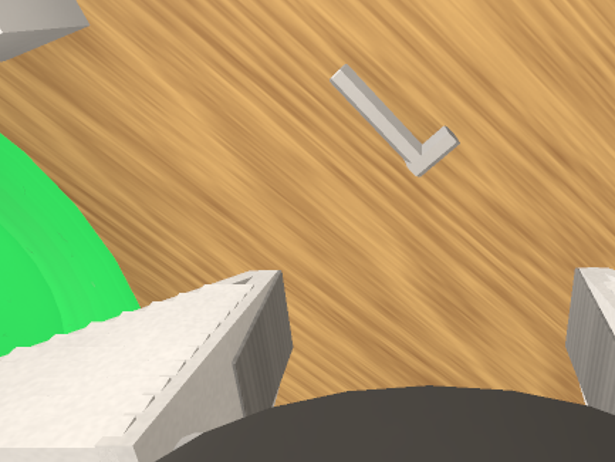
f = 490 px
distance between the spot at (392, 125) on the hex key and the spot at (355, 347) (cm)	8
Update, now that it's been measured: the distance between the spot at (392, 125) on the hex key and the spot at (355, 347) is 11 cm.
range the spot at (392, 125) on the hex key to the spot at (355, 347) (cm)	11
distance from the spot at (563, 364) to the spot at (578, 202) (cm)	8
